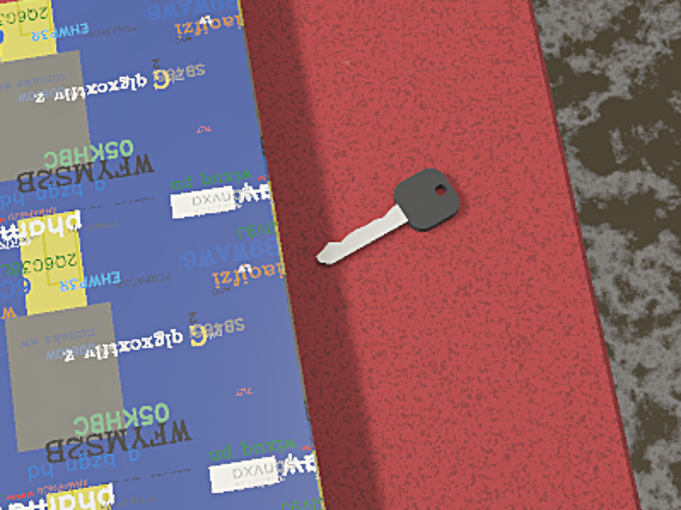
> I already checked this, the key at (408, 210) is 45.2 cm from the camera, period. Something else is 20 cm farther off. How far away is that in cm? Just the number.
65.2
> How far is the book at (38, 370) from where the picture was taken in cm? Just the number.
42.4
